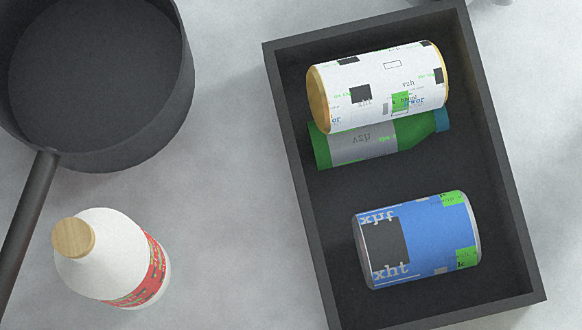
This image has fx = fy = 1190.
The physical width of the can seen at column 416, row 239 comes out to 7.2 centimeters.
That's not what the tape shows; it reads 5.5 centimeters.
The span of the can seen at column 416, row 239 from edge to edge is 5.5 centimeters.
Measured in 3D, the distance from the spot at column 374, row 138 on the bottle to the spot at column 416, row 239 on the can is 8.4 centimeters.
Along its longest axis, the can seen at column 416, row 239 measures 8.5 centimeters.
